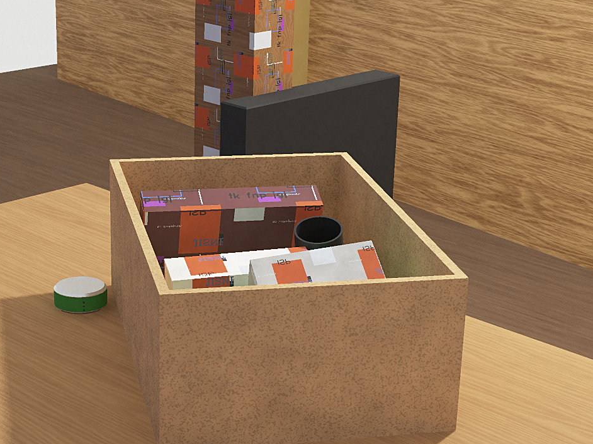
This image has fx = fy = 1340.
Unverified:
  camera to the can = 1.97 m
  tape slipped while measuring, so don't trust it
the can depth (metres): 2.13
